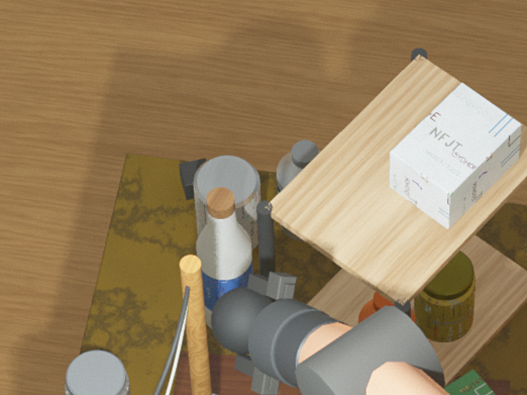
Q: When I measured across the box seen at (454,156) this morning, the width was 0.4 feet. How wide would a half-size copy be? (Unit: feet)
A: 0.2 feet
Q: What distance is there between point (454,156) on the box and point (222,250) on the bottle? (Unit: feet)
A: 0.9 feet
